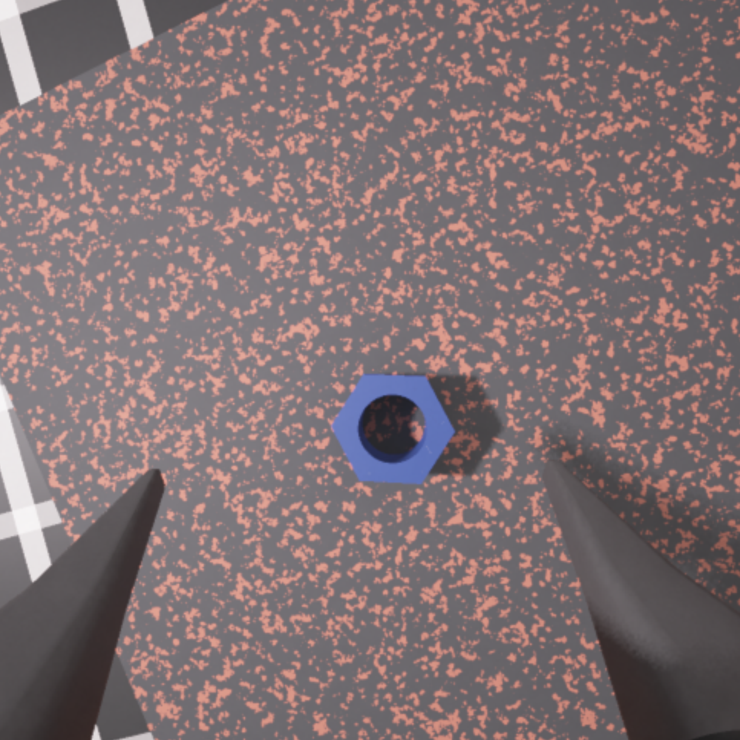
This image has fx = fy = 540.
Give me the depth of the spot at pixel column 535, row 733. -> In camera coordinates, the spot at pixel column 535, row 733 has a depth of 210 millimetres.
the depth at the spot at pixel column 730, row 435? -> The camera sees the spot at pixel column 730, row 435 at a depth of 206 millimetres.
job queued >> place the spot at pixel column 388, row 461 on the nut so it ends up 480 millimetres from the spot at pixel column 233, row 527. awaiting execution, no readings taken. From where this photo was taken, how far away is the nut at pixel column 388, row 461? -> The nut at pixel column 388, row 461 is at a depth of 196 millimetres.
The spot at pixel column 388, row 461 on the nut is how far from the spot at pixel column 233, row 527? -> A straight line from the spot at pixel column 388, row 461 on the nut to the spot at pixel column 233, row 527 would be 73 millimetres long.
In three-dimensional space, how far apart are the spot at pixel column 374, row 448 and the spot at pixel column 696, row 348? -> Between the spot at pixel column 374, row 448 and the spot at pixel column 696, row 348, the distance is 128 millimetres.
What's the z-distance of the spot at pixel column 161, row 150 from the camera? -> The distance between the lens and the spot at pixel column 161, row 150 is 220 millimetres.
